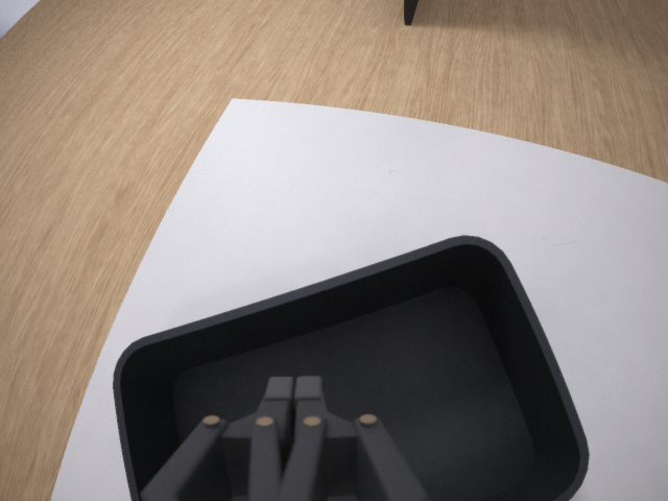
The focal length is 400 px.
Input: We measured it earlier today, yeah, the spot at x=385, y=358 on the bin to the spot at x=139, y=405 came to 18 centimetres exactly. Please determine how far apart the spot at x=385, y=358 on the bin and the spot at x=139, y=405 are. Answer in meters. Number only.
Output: 0.18
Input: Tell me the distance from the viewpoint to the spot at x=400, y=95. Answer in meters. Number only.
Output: 1.655
